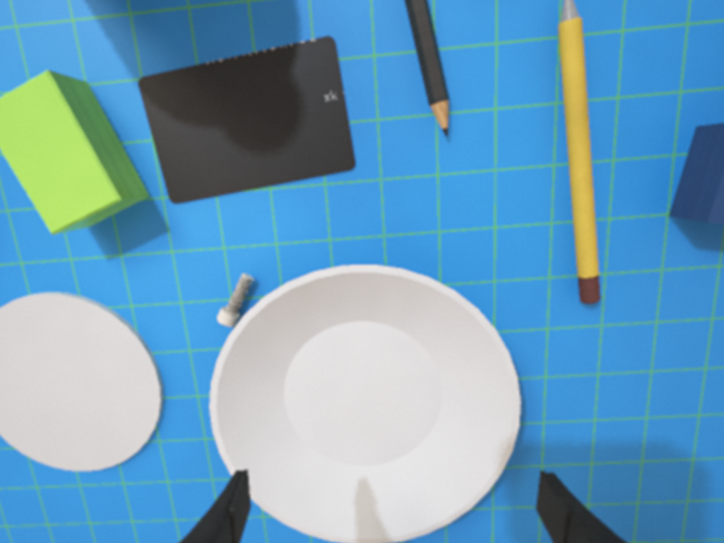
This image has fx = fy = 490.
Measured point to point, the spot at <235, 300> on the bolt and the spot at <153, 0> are 128 millimeters apart.
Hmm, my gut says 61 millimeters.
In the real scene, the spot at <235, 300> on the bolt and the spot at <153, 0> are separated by 128 millimeters, point to point.
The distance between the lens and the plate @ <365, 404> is 239 millimeters.
